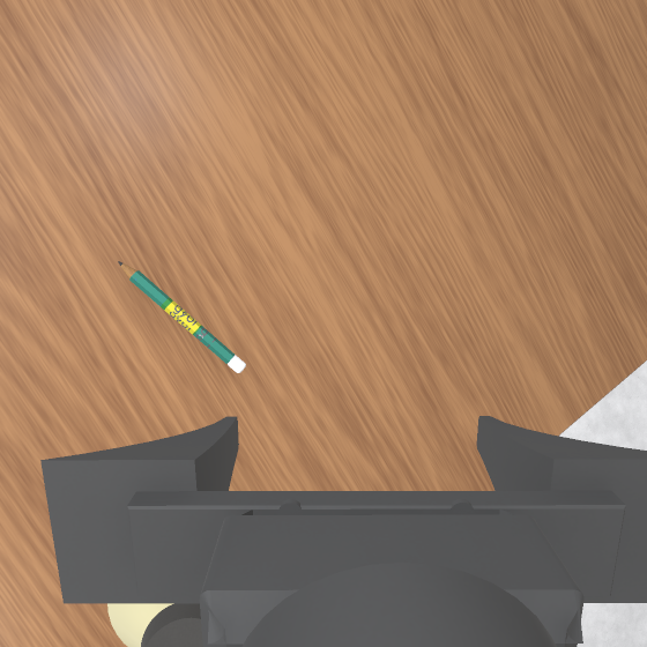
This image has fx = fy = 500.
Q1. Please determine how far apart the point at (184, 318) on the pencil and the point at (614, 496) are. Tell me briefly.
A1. 30.8 cm

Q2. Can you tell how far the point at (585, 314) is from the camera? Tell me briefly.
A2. That's 48.4 cm.

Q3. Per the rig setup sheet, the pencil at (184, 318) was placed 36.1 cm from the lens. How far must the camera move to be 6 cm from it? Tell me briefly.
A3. It works out to 30.1 cm.

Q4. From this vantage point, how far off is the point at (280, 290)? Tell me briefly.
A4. Depth: 39.3 cm.

